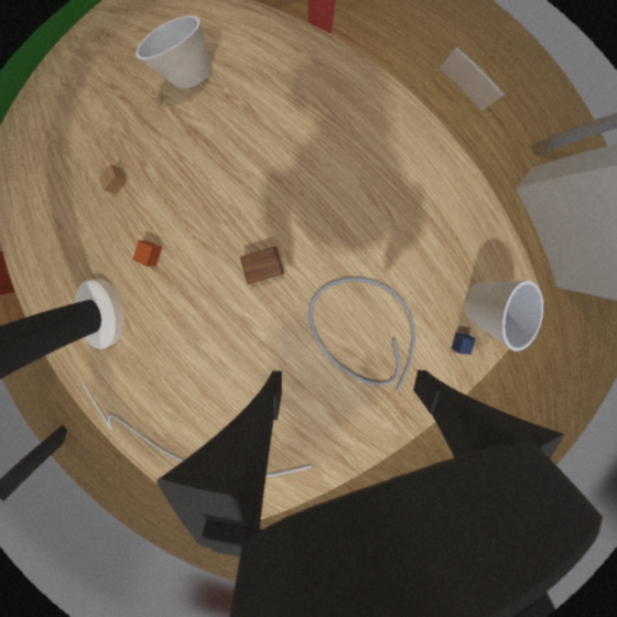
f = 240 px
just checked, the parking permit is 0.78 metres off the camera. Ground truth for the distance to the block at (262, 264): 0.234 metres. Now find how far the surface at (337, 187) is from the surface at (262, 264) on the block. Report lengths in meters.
I get 0.118 metres.

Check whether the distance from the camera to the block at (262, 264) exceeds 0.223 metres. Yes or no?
Yes

